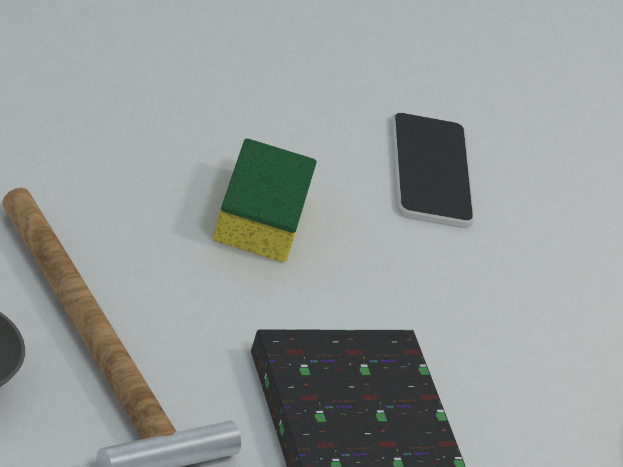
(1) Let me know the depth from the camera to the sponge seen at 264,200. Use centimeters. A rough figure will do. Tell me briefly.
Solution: Estimated at 208 cm.
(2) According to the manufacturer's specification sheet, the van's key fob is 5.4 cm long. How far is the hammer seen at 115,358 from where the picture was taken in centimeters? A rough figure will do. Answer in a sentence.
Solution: It's about 192 cm away.
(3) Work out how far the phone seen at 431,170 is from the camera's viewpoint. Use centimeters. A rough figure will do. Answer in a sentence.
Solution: The camera is 222 cm from the phone seen at 431,170.
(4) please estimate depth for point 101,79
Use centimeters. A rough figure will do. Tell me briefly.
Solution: Roughly 222 cm from the viewpoint.
